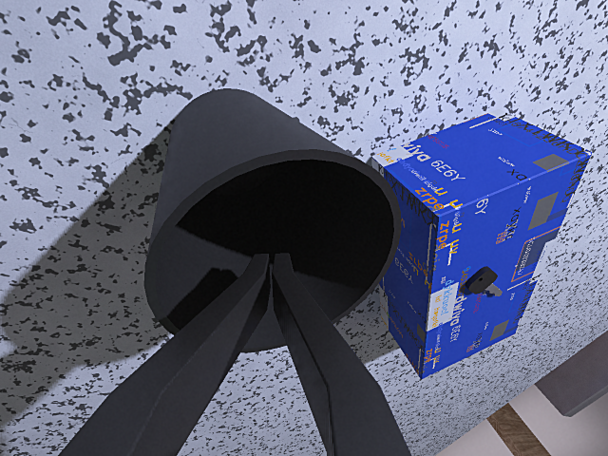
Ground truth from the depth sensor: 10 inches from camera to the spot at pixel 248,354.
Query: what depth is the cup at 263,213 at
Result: approximately 6.2 inches
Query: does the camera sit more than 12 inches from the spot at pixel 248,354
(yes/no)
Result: no
